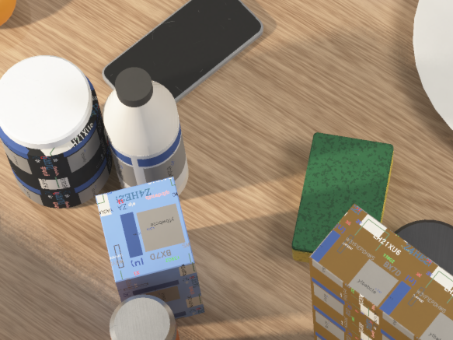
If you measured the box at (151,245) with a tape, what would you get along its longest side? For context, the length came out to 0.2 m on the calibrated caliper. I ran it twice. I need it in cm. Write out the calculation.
Actual size ≈ 20.0 cm (your figure)
Answer: 20.0 cm
